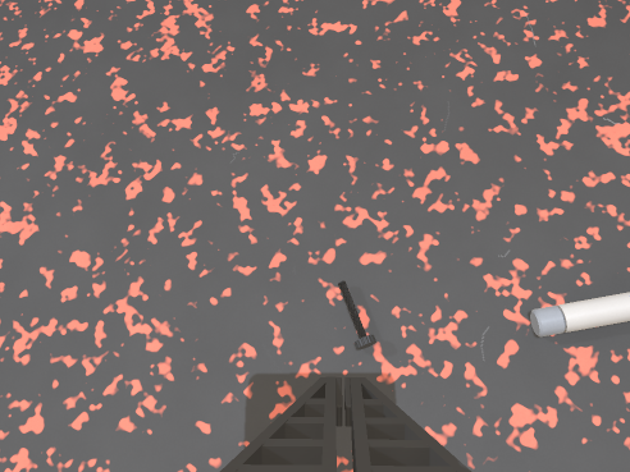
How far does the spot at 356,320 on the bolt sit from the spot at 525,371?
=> About 7.7 centimetres.
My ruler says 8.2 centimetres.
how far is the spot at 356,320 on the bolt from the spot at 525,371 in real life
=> 8.2 centimetres, going by the figure you gave.
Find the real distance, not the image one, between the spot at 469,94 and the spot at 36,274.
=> 25.9 centimetres
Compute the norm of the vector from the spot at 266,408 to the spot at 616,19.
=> Straight line: 29.7 centimetres.
